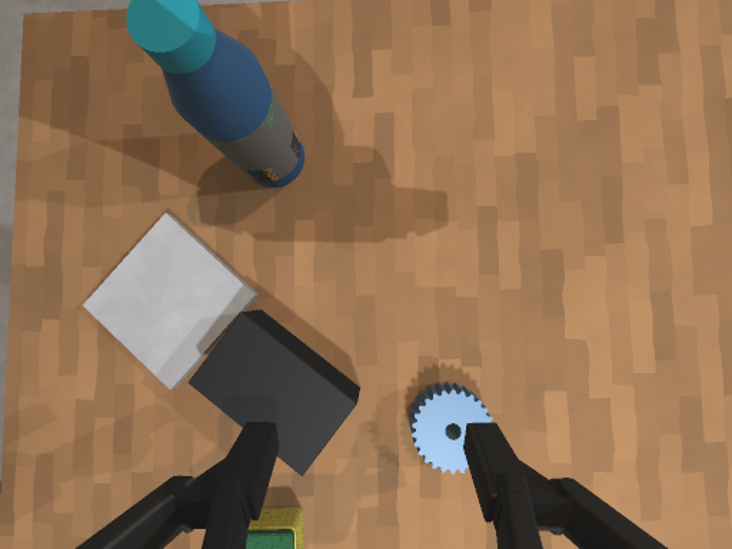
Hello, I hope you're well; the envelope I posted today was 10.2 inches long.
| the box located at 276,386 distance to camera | 8.7 inches |
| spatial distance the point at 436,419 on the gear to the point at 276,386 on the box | 4.4 inches |
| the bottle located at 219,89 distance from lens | 6.1 inches |
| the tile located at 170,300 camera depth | 10.2 inches |
